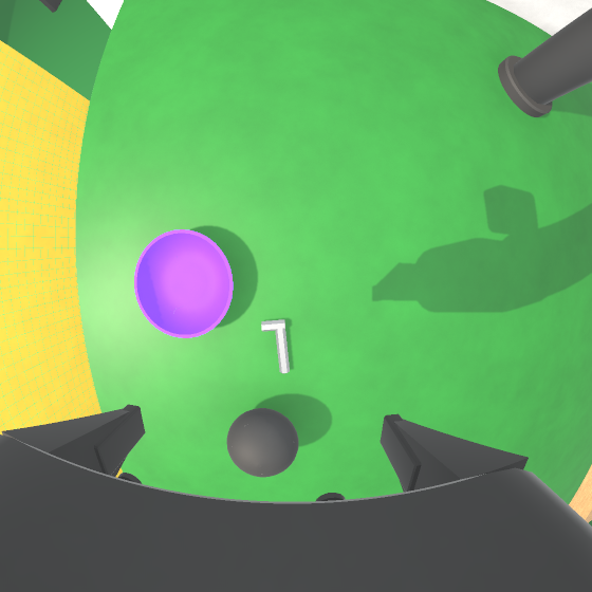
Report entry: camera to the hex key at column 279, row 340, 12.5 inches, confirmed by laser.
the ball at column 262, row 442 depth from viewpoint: 10.5 inches
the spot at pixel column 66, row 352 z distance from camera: 24.8 inches
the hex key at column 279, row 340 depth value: 12.5 inches
